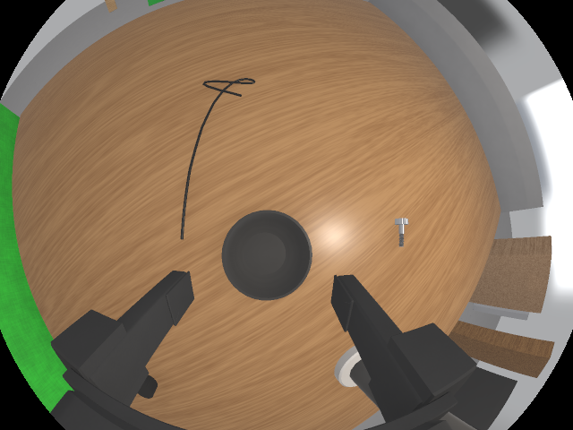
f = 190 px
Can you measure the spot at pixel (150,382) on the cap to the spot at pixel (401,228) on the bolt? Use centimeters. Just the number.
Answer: 46.5
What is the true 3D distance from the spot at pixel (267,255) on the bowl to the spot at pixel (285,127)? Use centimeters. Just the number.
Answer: 17.8
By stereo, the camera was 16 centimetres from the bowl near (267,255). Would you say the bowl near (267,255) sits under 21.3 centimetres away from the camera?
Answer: yes
